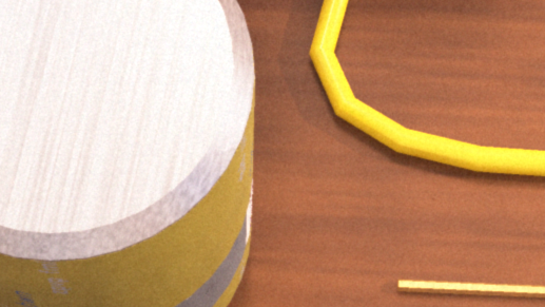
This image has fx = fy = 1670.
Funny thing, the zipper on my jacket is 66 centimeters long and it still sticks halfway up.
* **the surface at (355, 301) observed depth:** 41.4 centimeters
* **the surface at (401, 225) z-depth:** 42 centimeters
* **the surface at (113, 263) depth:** 31.3 centimeters
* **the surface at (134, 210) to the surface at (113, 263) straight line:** 1.4 centimeters
